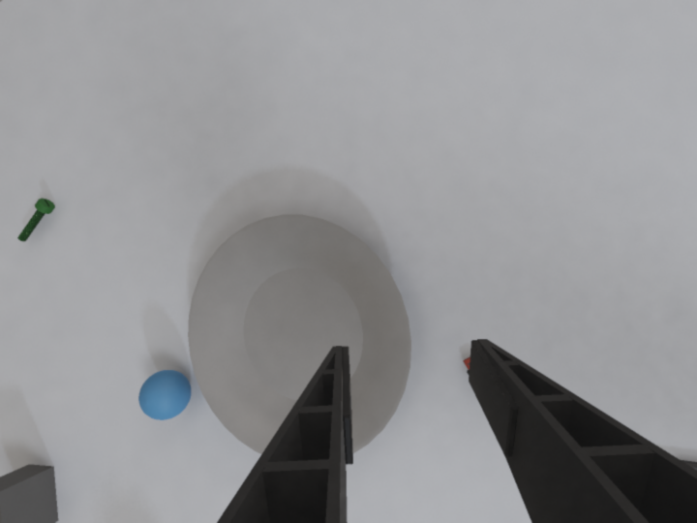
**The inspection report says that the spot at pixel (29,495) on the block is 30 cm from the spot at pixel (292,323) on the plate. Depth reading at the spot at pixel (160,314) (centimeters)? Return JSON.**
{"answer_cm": 32.8}

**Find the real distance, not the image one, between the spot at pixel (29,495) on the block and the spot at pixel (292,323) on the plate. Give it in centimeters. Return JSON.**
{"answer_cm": 30}

